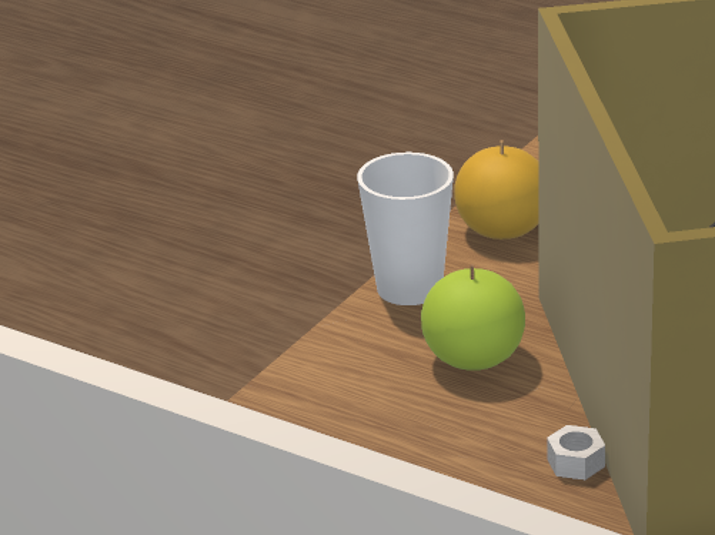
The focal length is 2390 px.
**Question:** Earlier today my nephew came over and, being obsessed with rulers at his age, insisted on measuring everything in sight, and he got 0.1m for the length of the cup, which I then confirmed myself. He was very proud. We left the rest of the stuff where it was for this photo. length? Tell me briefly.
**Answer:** 0.1m end to end.

